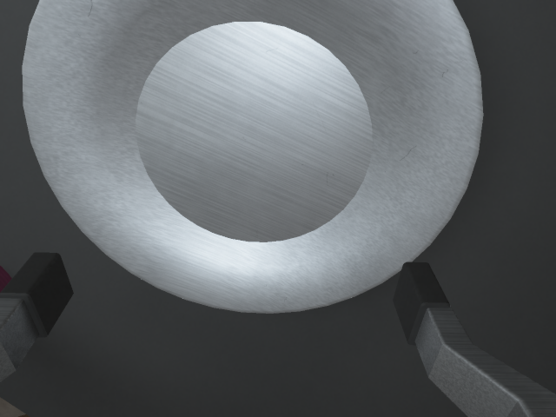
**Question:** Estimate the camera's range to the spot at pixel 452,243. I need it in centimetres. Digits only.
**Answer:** 26

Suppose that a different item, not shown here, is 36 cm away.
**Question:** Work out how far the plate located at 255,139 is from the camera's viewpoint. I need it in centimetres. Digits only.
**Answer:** 22

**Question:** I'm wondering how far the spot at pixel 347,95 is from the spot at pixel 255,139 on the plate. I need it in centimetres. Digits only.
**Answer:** 6

